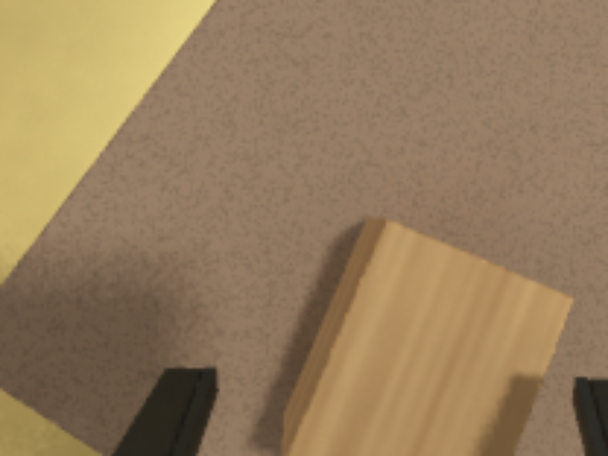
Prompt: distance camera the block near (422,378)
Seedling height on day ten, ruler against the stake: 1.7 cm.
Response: 17 cm

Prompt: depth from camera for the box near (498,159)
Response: 21.2 cm

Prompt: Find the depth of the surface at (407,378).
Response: 17 cm

